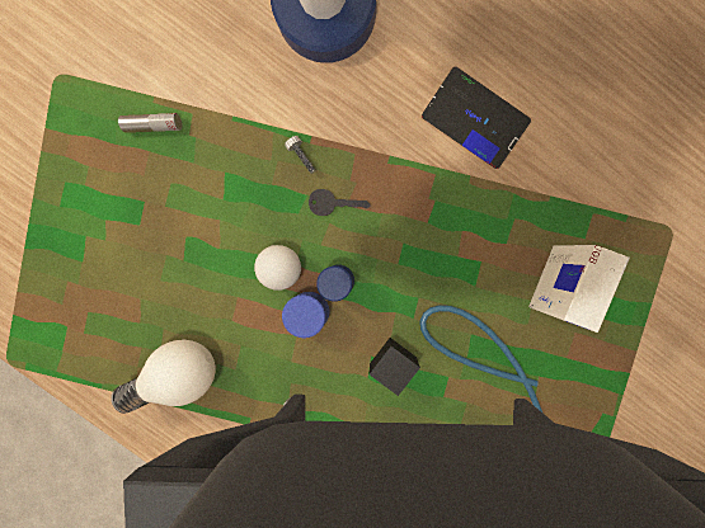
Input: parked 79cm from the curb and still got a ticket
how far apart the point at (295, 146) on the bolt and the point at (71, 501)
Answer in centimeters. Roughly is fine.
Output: 177
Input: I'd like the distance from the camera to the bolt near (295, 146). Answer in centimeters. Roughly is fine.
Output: 33
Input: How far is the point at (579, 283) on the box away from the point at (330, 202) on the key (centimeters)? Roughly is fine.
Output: 22
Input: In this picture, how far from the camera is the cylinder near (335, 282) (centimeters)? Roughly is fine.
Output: 31
